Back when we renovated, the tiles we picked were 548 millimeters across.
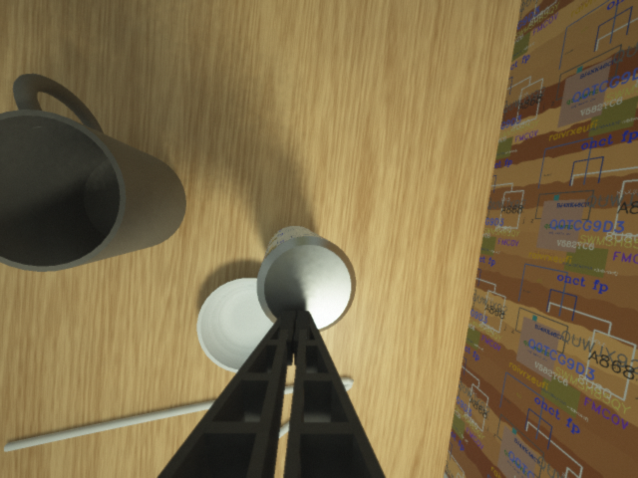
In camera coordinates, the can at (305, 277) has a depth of 147 millimeters.
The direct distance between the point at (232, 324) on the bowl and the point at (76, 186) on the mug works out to 175 millimeters.
